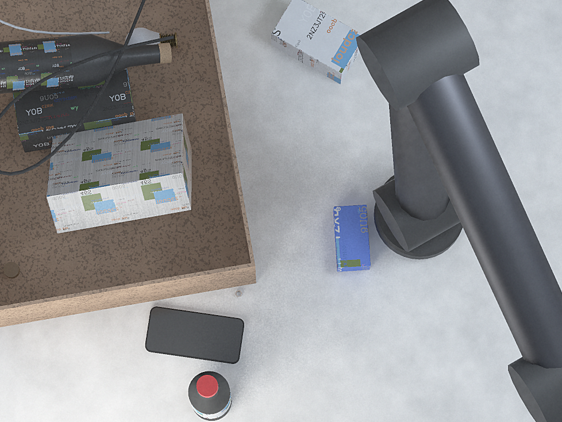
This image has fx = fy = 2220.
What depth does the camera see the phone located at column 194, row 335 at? approx. 331cm
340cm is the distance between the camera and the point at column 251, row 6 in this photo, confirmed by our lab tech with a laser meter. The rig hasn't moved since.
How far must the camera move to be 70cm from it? 270cm
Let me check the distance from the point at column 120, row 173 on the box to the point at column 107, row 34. approx. 31cm
